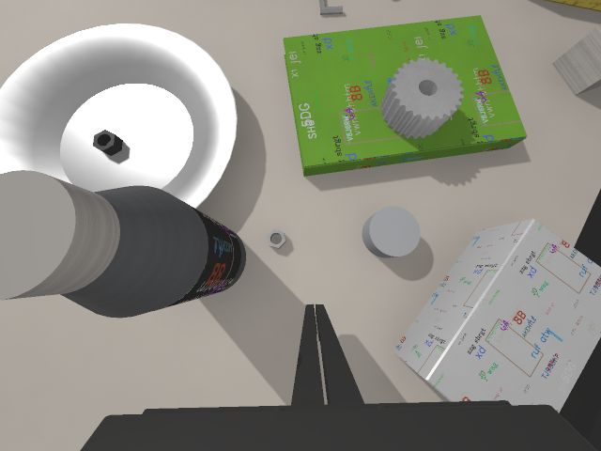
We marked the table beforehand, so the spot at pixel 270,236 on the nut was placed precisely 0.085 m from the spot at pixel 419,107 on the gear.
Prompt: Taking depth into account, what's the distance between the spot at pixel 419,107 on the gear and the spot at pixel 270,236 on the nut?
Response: A straight line from the spot at pixel 419,107 on the gear to the spot at pixel 270,236 on the nut would be 0.085 m long.

